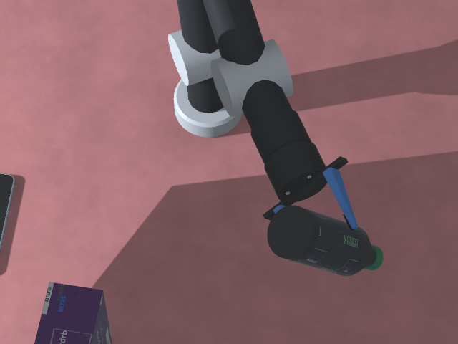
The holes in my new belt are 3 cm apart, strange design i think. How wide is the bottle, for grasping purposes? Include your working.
Depth ≈ 225.0 cm
Opposite edges: (317, 268), (333, 218)
Size in pixels = √((333 - 317)² + (268 - 218)²) = 52 px
Focal length ≈ 1970 px
Real size = depth × size in pixels / focal length = 225.0 × 52 / 1970 = 5.9 cm
